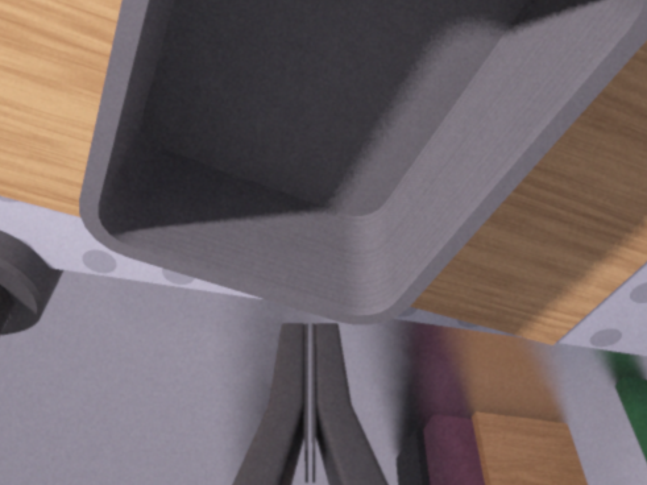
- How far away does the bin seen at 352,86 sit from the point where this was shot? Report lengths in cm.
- 27.1 cm
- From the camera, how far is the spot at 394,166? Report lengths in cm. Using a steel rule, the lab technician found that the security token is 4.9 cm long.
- 30.4 cm
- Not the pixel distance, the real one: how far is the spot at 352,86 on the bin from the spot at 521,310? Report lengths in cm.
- 21.2 cm
